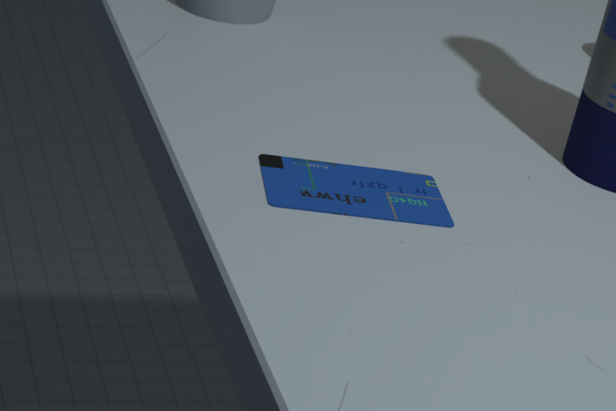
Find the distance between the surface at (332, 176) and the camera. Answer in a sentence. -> Measured from the camera, the surface at (332, 176) is 0.652 meters away.
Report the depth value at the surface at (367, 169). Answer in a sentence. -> The range from the camera to the surface at (367, 169) is 0.668 meters.
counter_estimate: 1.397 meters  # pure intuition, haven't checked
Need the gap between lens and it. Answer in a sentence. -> The z-distance from the camera to the surface at (367, 169) is 0.668 meters.
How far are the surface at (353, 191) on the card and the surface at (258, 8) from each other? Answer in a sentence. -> As the crow flies, the surface at (353, 191) on the card to the surface at (258, 8) is 0.22 meters.
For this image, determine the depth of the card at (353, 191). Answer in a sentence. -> The distance from the camera to the card at (353, 191) is 0.643 meters.
